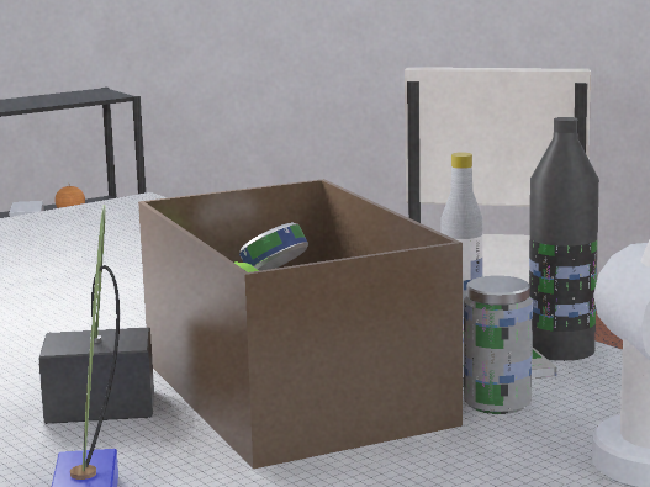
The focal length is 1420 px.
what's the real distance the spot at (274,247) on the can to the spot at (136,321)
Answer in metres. Roughly 0.37 metres in a straight line.
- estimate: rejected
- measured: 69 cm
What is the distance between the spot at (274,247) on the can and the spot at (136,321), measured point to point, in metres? 0.69 metres
